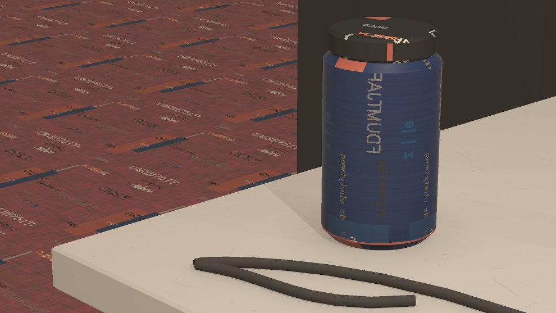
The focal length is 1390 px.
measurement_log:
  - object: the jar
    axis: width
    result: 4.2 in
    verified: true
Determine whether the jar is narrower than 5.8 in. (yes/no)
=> Yes.
